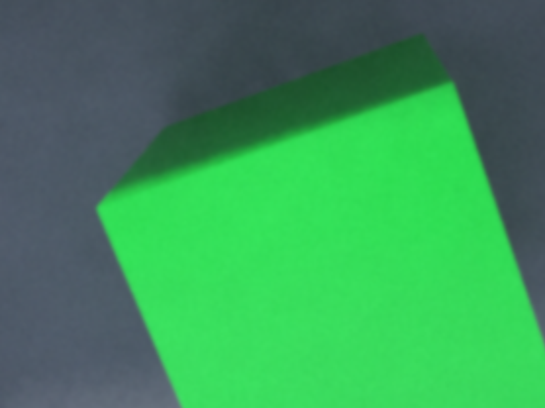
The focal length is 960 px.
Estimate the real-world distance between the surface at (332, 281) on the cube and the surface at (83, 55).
78 millimeters

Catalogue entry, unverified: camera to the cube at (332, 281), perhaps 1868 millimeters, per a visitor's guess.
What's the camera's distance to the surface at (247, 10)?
183 millimeters

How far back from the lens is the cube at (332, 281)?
141 millimeters

